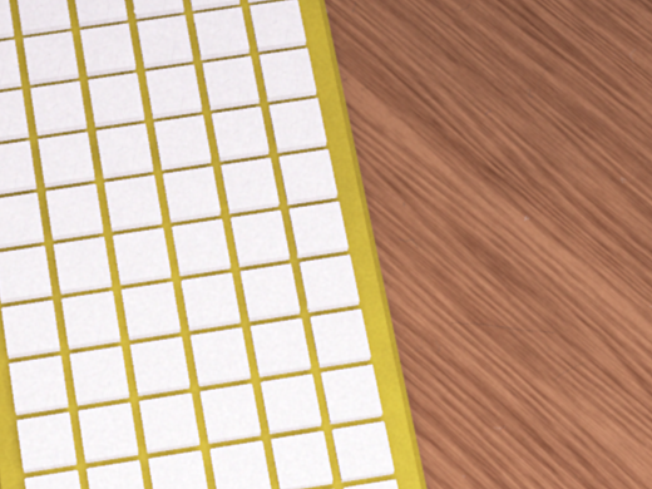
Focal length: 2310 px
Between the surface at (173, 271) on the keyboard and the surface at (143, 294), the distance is 13 millimeters.
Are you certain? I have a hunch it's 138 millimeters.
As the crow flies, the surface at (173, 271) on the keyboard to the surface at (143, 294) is 13 millimeters.
